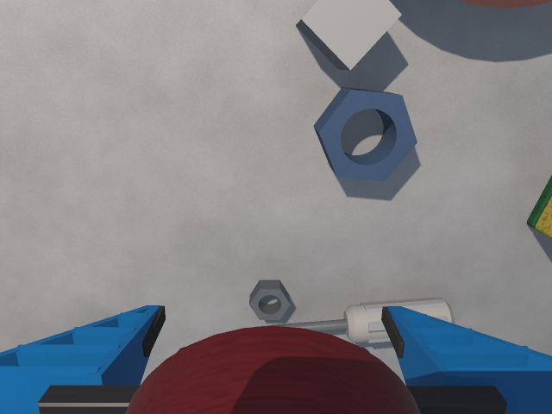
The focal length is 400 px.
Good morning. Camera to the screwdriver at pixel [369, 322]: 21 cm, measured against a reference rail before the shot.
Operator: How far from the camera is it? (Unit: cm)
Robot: 21 cm.
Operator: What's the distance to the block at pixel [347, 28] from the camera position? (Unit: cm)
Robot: Roughly 15.4 cm.
